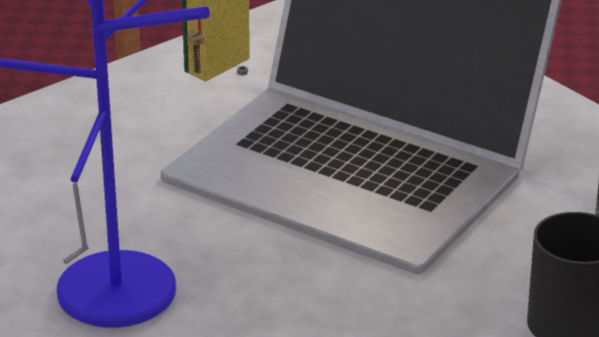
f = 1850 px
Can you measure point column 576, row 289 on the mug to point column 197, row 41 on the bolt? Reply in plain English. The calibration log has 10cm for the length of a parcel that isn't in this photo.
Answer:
45cm
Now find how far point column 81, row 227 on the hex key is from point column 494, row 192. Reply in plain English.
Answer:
They're about 55cm apart.
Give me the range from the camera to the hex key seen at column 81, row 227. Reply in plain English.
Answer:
Close to 175cm.
